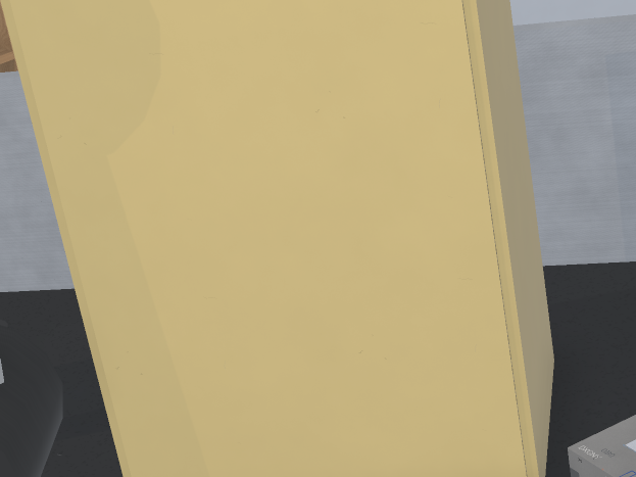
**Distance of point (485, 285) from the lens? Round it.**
92 cm.

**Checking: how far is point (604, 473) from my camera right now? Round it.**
88 cm.

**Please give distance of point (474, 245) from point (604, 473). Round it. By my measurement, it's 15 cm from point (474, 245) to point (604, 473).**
15 cm.

